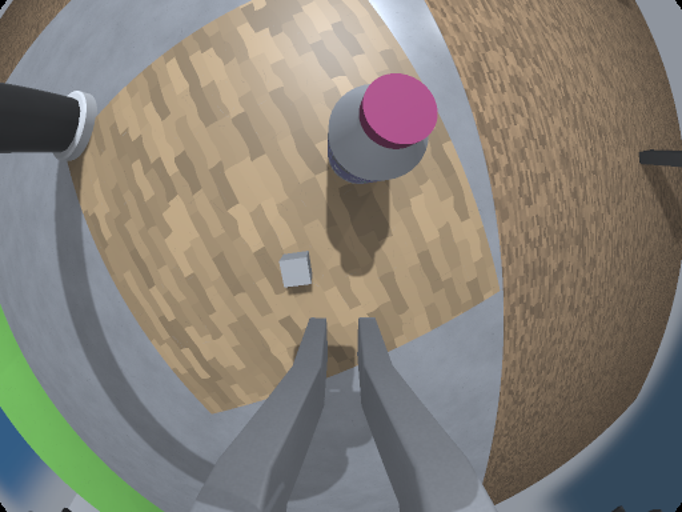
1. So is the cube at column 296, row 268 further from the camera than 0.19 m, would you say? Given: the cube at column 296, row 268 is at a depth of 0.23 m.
Yes.
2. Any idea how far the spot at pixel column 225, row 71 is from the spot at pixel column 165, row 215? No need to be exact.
0.16 m.
